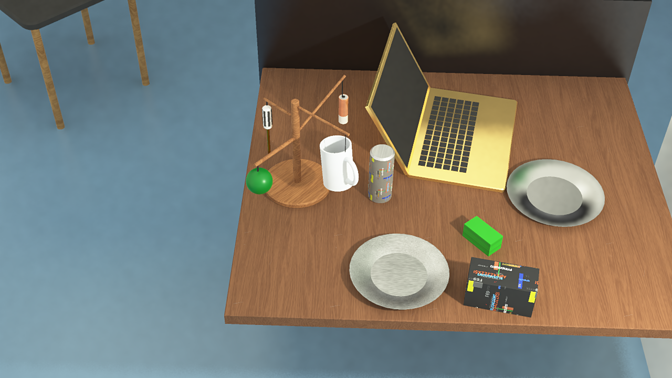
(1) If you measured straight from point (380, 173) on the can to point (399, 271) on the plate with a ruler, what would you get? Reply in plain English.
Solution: In the real scene, point (380, 173) on the can and point (399, 271) on the plate are separated by 0.7 feet, point to point.
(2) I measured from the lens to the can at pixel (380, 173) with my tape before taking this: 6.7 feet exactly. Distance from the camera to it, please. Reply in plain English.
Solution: The camera sees the can at pixel (380, 173) at a depth of 6.7 feet.
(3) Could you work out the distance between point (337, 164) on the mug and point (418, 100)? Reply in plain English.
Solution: The straight-line distance between point (337, 164) on the mug and point (418, 100) is 1.5 feet.
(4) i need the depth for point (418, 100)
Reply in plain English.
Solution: Point (418, 100) has a depth from the camera of 7.6 feet.
